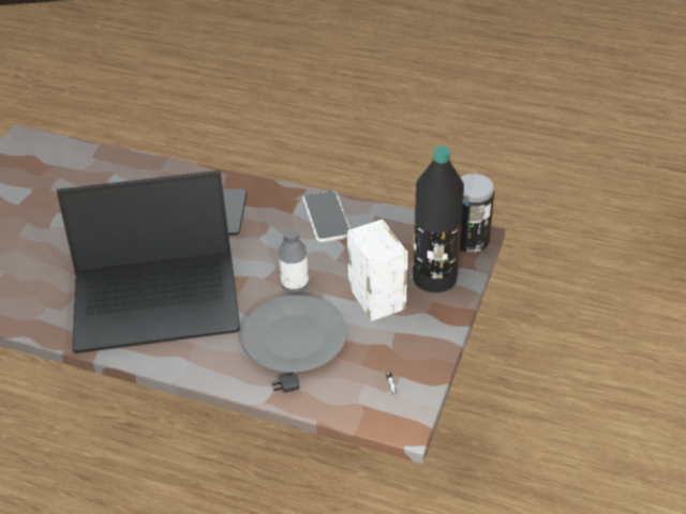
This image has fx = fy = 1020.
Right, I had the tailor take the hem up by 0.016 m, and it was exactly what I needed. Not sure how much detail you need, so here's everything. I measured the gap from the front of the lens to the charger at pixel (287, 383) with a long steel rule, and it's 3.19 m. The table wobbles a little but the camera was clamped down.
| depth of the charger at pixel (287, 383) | 3.19 m |
